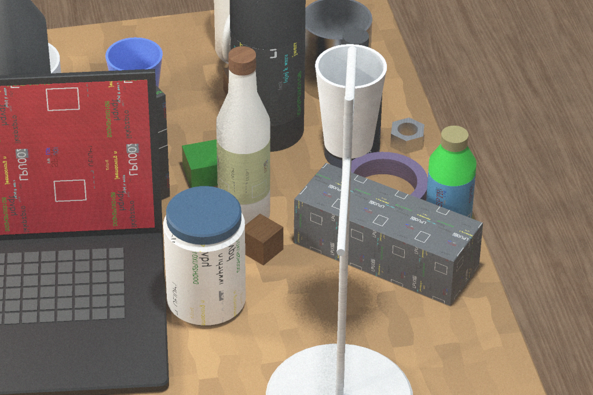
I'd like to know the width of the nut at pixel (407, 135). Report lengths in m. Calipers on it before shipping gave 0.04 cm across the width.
About 0.04 m, going by the photo. Is 0.04 cm a typo?

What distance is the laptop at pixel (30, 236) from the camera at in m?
approximately 2.23 m

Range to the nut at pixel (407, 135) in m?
approximately 2.36 m

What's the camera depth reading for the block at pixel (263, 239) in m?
approximately 2.2 m

